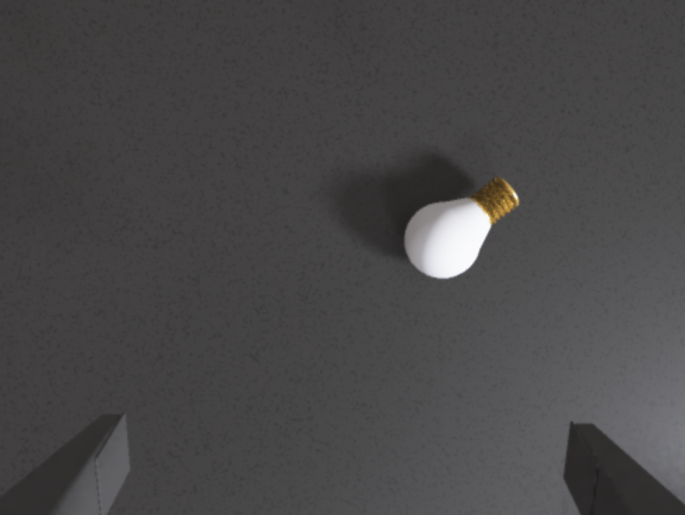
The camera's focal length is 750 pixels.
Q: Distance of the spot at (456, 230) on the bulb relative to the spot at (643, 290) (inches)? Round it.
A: Approx. 4 in.
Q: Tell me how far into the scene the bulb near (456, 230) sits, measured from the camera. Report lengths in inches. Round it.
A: Approx. 10 in.
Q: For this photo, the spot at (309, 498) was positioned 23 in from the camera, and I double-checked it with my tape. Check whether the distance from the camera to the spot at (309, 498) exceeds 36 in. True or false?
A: False.
